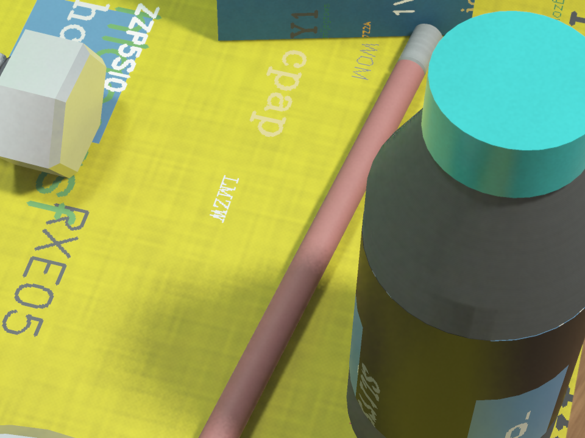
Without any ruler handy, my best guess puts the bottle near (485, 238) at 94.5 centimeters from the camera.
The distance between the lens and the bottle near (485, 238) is 25.8 centimeters.
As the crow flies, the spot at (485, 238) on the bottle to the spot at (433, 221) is 1 centimeter.
